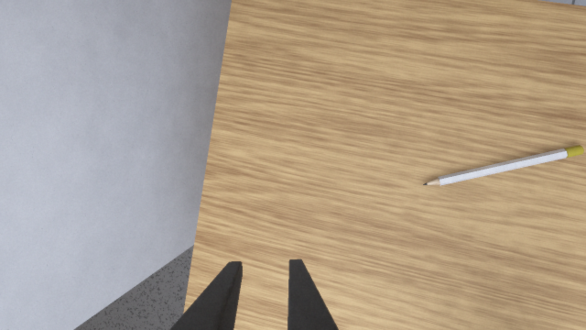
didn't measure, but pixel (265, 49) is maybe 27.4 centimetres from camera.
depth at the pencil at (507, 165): 33.3 centimetres
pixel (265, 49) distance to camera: 36.8 centimetres
